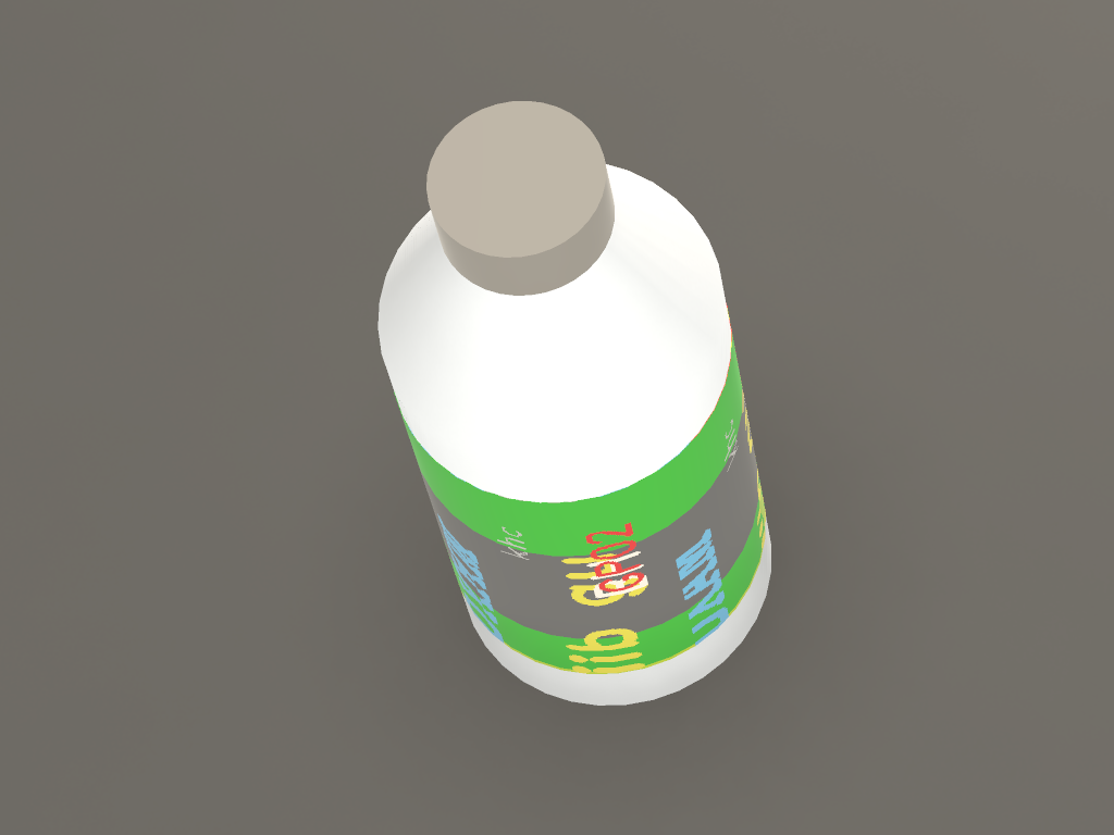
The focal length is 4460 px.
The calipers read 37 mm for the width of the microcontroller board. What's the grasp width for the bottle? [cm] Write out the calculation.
Distance from the camera ≈ 78.5 cm
Opposite edges: (409, 435), (737, 368)
Size in pixels = √((737 - 409)² + (435 - 368)²) = 335 px
True size = distance from the camera · size in pixels / focal length = 78.5 · 335 / 4460 = 5.9 cm
